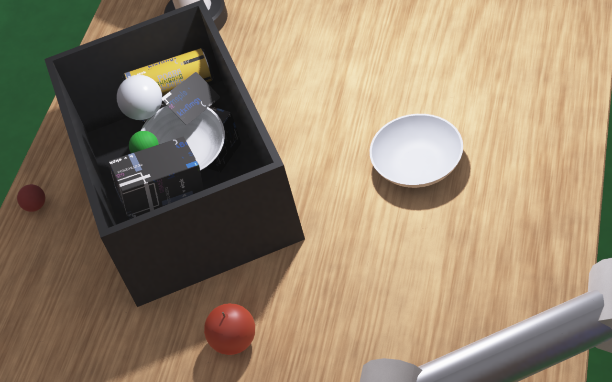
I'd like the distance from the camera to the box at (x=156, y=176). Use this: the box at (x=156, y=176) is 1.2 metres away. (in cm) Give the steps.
Distance = 120.0 cm (as stated)
There's nothing to calculate: the depth is 120.0 cm.
